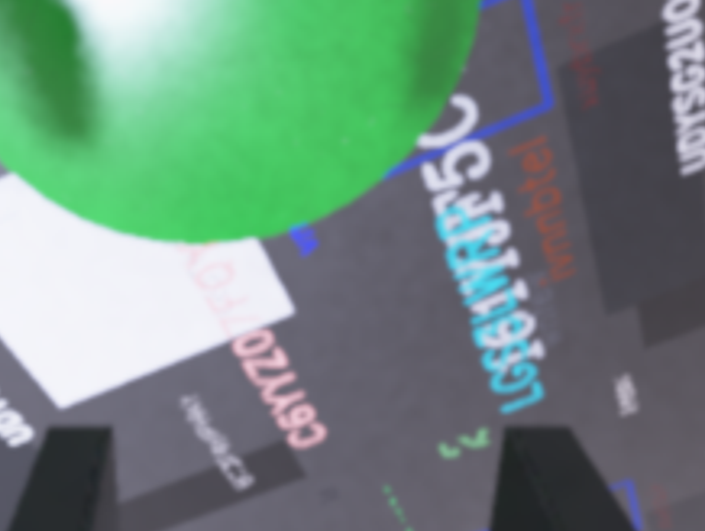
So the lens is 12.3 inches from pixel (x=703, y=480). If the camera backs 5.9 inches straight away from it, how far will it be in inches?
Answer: 18.2 inches
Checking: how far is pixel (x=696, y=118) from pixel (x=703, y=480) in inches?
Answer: About 5.8 inches
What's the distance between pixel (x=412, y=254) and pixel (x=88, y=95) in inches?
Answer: About 3.5 inches
